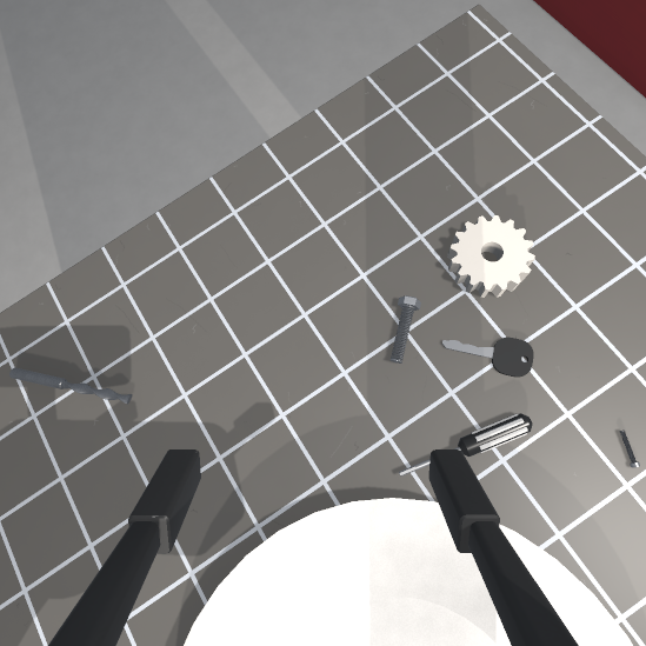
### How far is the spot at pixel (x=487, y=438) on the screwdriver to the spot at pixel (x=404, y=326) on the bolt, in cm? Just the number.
8.1

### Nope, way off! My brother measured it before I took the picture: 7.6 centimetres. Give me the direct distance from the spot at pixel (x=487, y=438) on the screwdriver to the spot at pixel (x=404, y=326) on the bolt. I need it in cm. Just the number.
7.6

